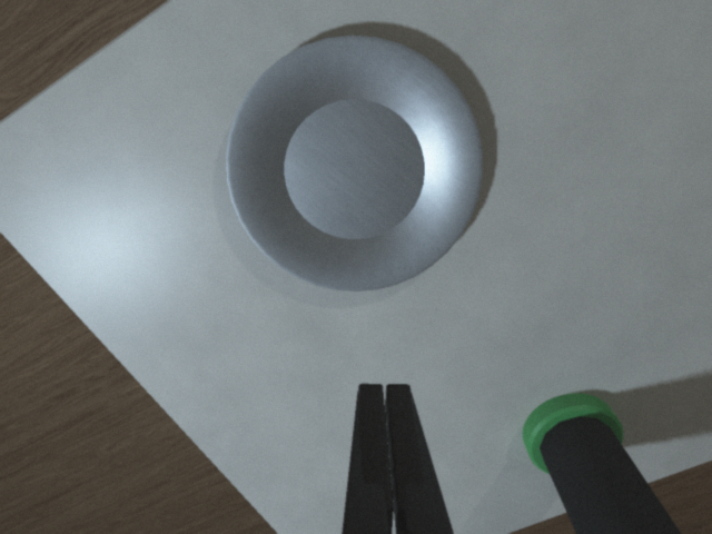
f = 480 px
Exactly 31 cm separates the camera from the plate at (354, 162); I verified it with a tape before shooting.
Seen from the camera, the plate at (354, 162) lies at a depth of 31 cm.
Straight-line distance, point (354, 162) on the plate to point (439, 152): 5.5 cm.
